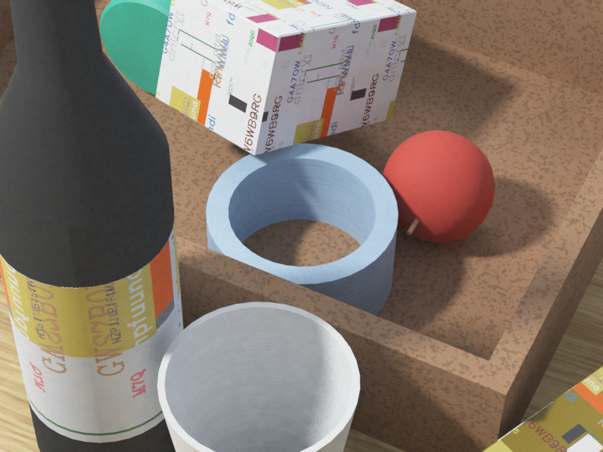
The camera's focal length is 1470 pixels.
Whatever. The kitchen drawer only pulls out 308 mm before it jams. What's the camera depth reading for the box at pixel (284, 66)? 749 mm
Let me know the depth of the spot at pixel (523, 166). 846 mm
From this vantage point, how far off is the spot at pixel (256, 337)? 658 mm
